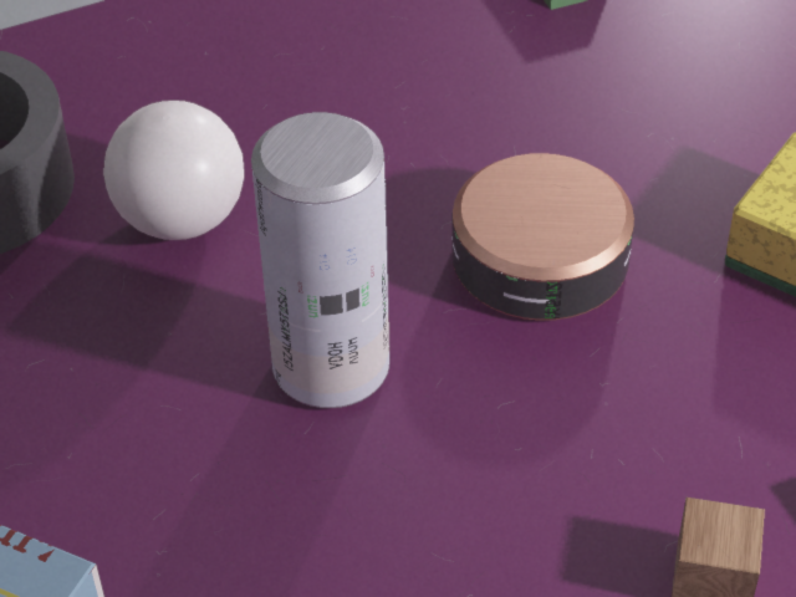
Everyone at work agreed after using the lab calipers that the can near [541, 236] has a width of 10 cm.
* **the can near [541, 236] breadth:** 10 cm
